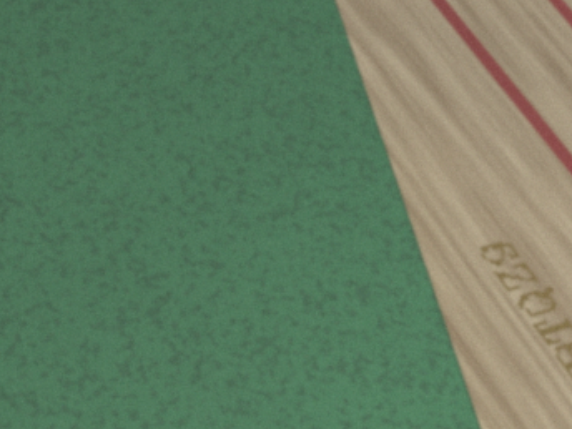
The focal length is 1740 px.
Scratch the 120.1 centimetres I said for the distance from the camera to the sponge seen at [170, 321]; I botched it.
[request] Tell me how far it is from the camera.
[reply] 22.9 centimetres
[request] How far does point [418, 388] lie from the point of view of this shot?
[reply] 23 centimetres
